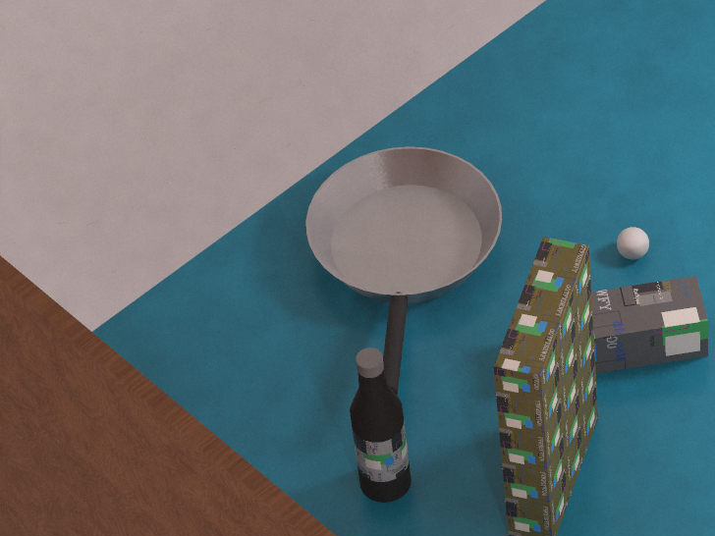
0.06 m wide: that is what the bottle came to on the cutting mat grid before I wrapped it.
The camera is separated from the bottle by 3.98 m.
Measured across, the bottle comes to 0.06 m.
